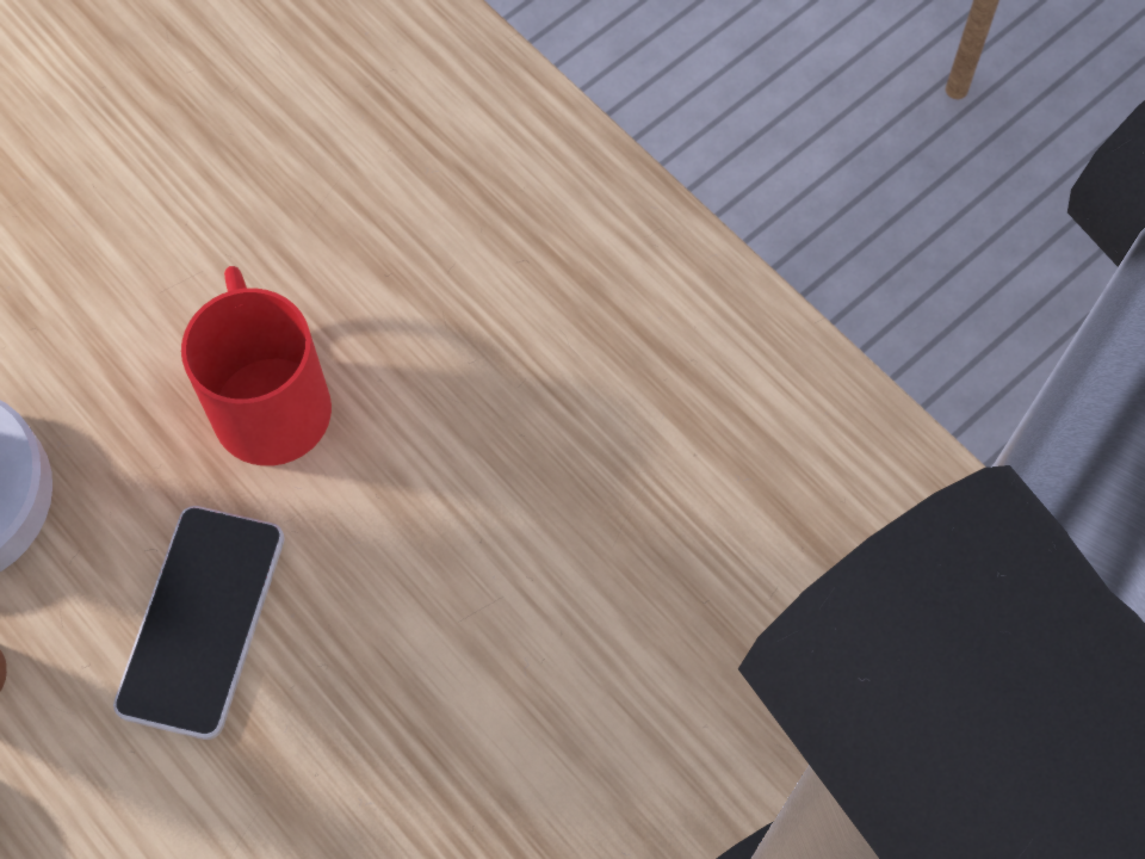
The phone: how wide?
69 mm.
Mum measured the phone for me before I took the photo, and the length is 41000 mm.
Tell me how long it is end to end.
I think there's been a mix-up: it looks like 142 mm, not 41000 mm.
